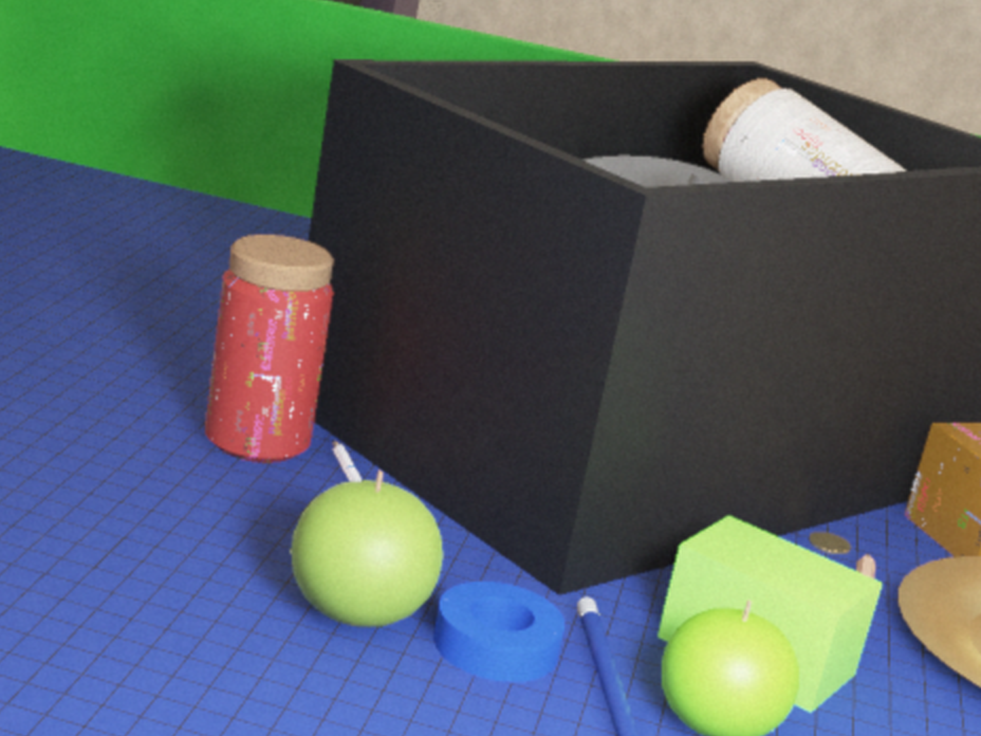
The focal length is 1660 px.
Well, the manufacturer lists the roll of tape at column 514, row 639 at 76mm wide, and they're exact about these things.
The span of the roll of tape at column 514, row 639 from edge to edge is 76mm.
